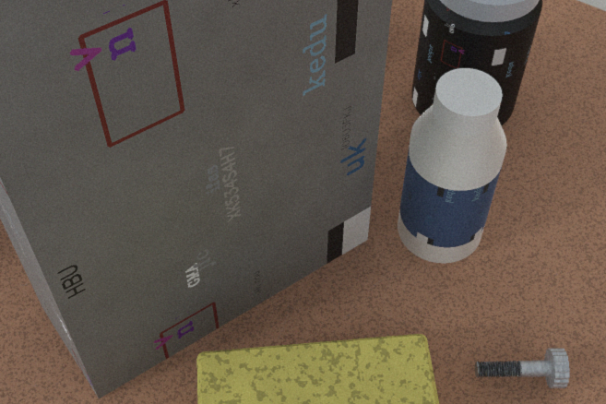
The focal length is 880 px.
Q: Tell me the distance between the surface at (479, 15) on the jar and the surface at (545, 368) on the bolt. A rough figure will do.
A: roughly 7 inches
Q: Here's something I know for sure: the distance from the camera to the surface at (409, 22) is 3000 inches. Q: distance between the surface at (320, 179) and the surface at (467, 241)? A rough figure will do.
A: roughly 4 inches
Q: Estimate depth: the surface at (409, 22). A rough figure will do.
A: Roughly 23 inches. The 3000 inches figure must have the wrong number or unit.
